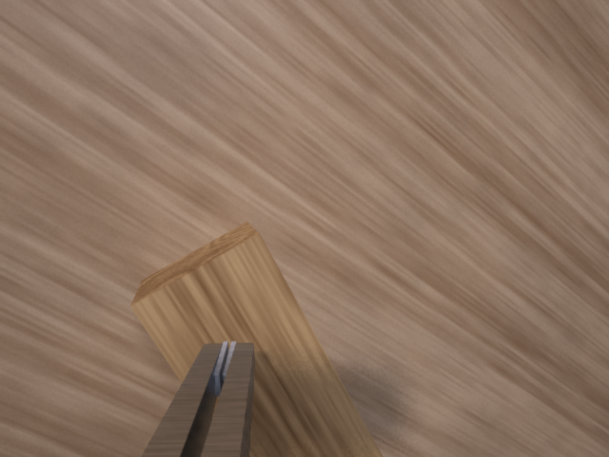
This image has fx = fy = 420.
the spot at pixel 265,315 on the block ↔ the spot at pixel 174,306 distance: 3 cm.
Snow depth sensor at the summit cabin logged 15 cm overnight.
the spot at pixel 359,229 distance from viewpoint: 19 cm.
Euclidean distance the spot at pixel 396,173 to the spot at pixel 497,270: 8 cm.
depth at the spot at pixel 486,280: 21 cm.
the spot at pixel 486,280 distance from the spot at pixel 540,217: 4 cm.
